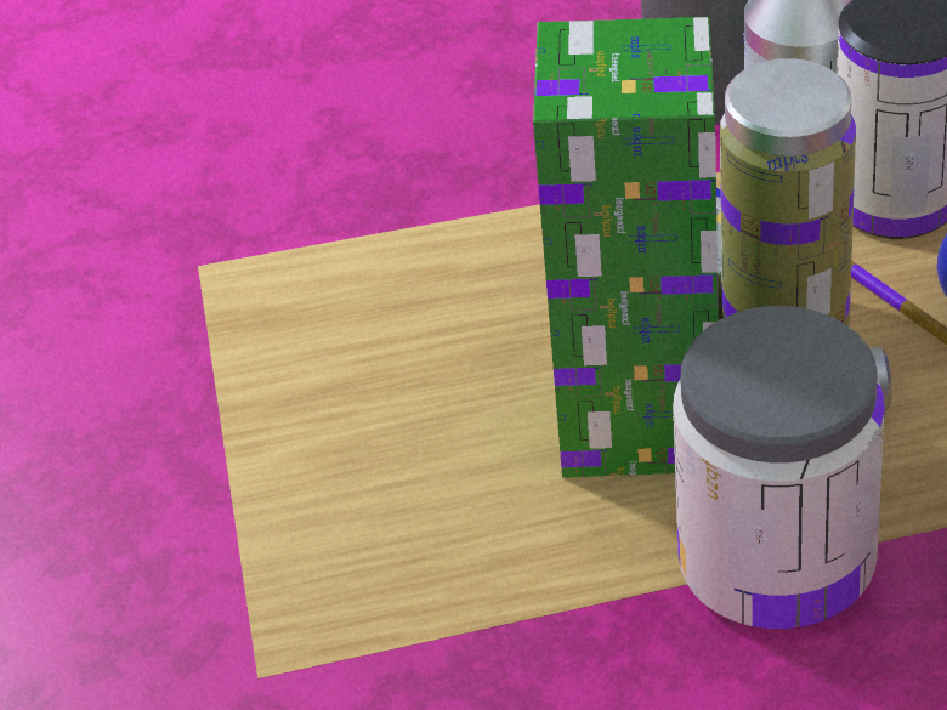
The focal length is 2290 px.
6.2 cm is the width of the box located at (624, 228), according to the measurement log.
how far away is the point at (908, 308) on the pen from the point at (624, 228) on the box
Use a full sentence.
The direct distance between the point at (624, 228) on the box and the point at (908, 308) on the pen works out to 18.9 cm.

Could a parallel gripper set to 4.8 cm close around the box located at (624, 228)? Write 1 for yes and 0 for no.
0

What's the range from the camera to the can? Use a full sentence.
Measured from the camera, the can is 96 cm away.

